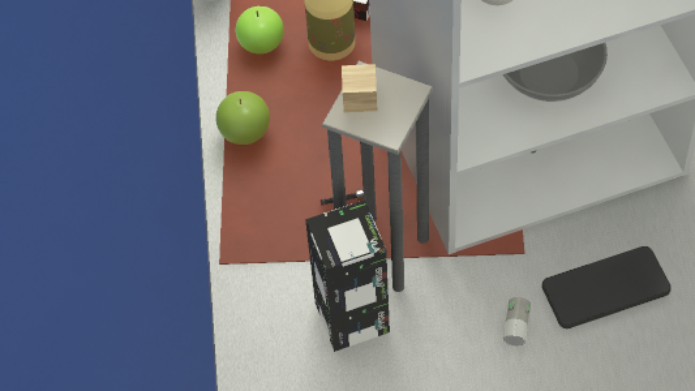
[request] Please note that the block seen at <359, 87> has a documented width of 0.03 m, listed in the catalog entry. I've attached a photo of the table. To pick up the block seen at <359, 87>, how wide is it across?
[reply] 0.03 m
